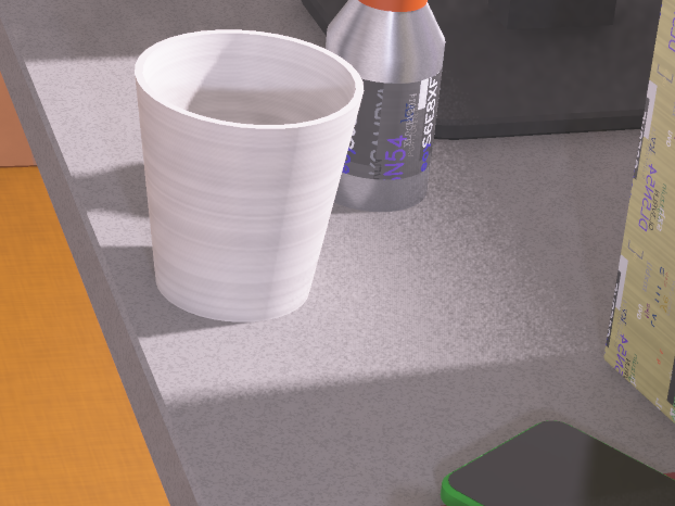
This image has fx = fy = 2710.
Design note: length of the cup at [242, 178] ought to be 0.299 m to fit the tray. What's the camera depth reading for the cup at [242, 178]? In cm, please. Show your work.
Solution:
Physical size ≈ 11.2 cm
Endpoints: (186, 311), (261, 32)
Apparent size = sqrt((261 - 186)^2 + (311 - 32)^2) = 289 px
Distance = focal length * physical size / apparent size = 2710 * 11.2 / 289 = 105.0 cm
